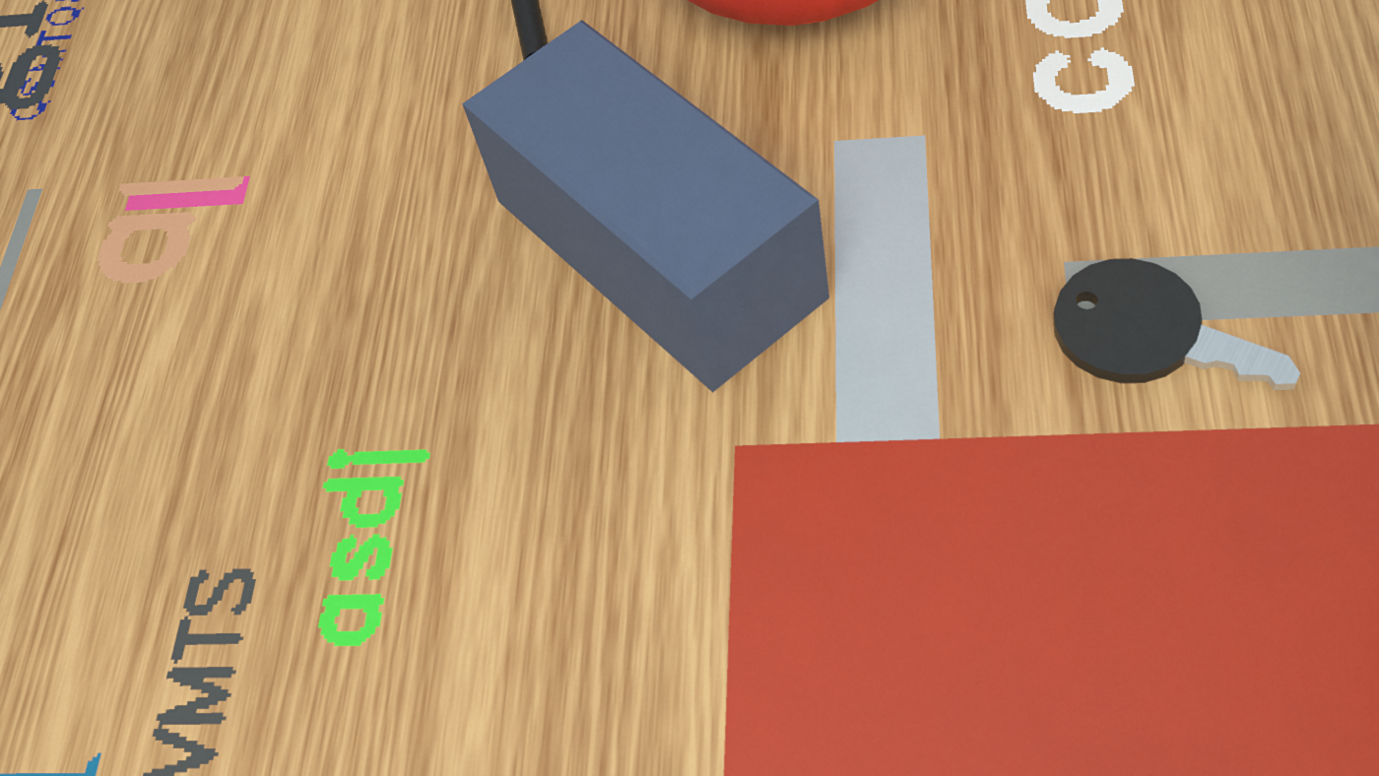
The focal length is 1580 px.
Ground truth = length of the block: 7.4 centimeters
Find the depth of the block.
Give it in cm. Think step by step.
True size ≈ 7.4 cm, as given
Edge pixels: (511, 69), (796, 323)
Apparent size = √((796 - 511)² + (323 - 69)²) = 382 px
Distance = focal length × true size / apparent size = 1580 × 7.4 / 382 = 30.6 cm
